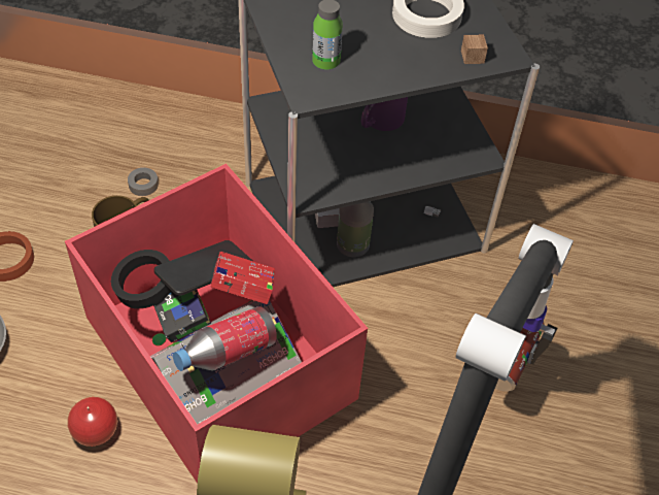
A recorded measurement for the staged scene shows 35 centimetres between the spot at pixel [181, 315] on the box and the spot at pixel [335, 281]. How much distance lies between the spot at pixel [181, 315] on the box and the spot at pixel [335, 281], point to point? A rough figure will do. 35 centimetres
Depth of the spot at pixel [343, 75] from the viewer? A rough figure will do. about 152 centimetres
